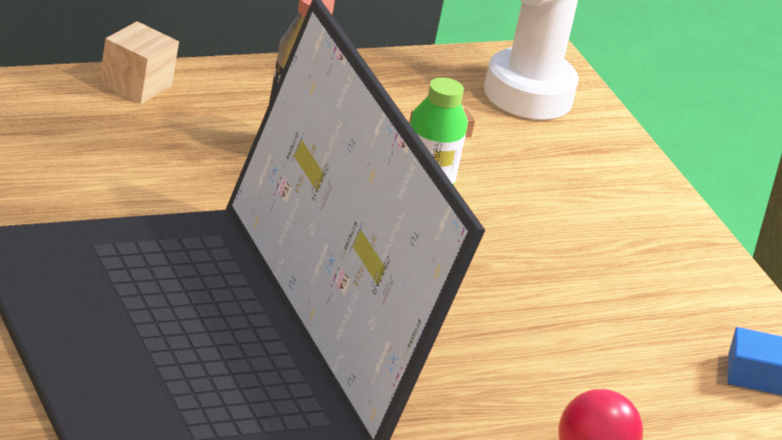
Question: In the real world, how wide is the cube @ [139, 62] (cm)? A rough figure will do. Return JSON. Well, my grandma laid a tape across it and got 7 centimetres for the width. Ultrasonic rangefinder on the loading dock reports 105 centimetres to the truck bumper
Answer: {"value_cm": 7}

